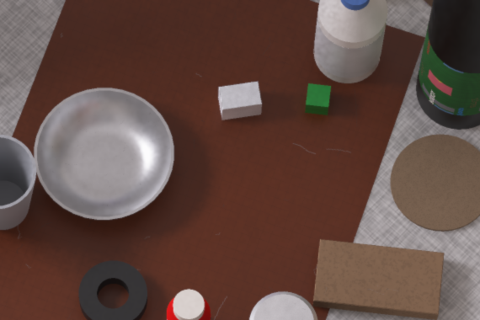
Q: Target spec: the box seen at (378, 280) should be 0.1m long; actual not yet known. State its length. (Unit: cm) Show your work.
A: Depth ≈ 297.8 cm
Endpoints: (317, 272), (441, 286)
Span in the image = √((441 − 317)² + (286 − 272)²) = 125 px
Focal length ≈ 3000 px
Actual span = depth × span in the image ÷ focal length = 297.8 × 125 ÷ 3000 = 12.4 cm
